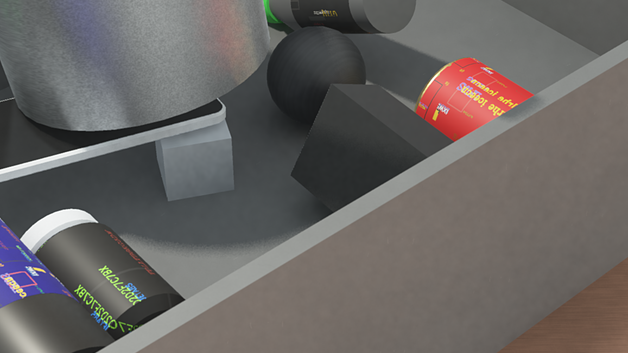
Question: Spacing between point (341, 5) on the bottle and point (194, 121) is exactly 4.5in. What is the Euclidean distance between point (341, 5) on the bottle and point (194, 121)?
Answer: 4.5in

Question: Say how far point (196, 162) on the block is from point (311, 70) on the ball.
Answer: roughly 3.1in

